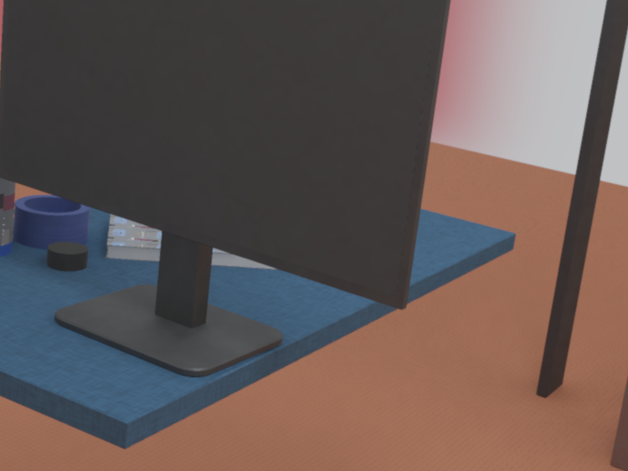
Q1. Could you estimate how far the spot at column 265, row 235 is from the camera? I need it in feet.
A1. approximately 4 feet

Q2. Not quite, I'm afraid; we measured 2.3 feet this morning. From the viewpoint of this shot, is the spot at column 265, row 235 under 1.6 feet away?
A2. no

